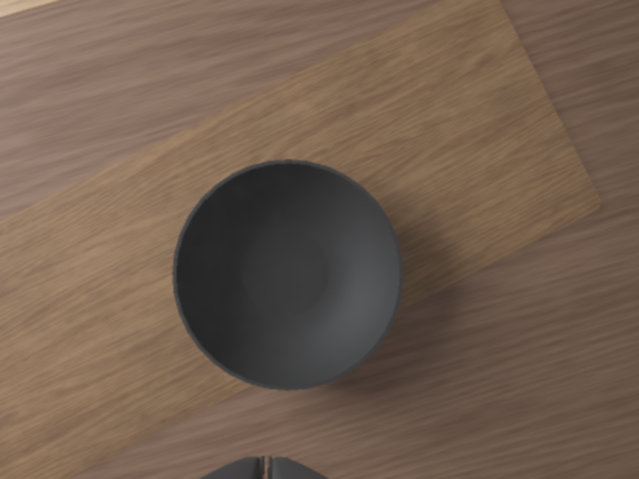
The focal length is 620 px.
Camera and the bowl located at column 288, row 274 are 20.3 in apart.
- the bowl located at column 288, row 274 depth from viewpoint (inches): 20.3
